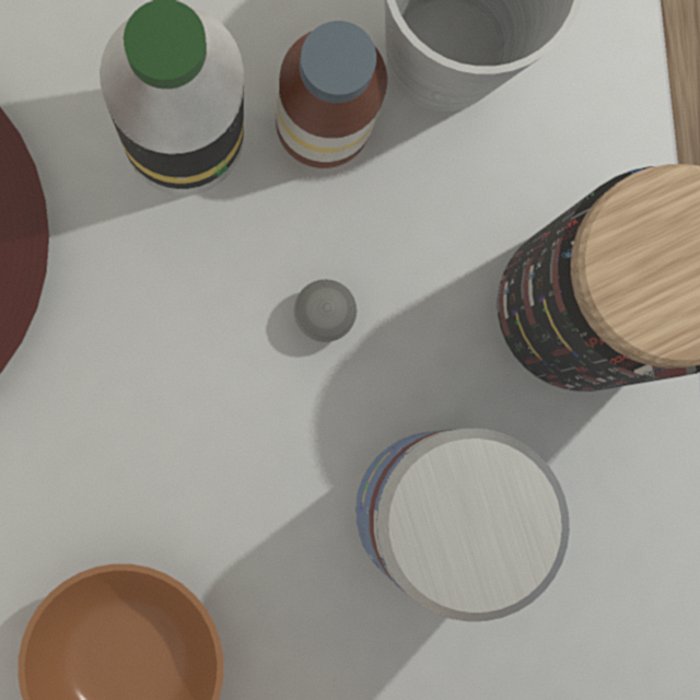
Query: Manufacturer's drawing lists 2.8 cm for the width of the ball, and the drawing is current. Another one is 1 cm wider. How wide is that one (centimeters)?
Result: 3.8 cm
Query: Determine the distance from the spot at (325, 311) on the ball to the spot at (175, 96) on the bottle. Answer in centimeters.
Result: 13.8 cm
